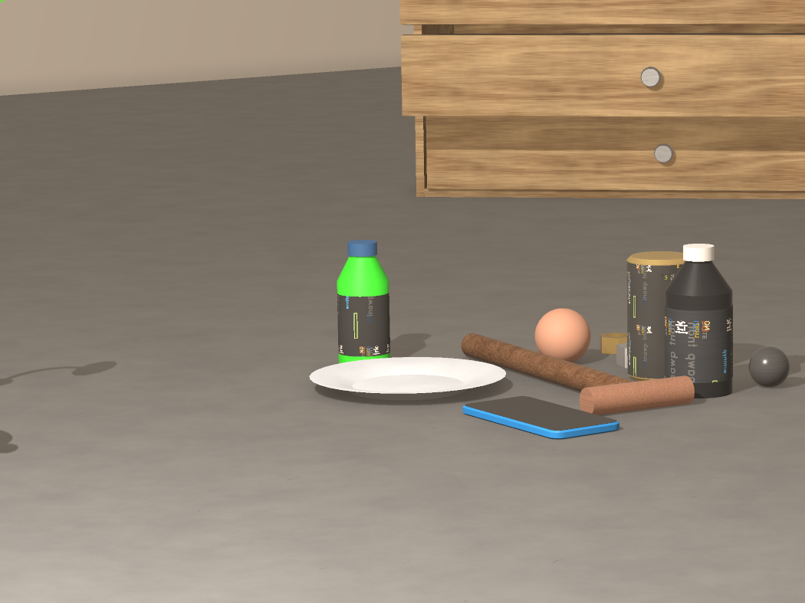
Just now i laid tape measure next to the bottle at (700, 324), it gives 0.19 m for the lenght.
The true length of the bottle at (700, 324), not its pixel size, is 0.19 m.
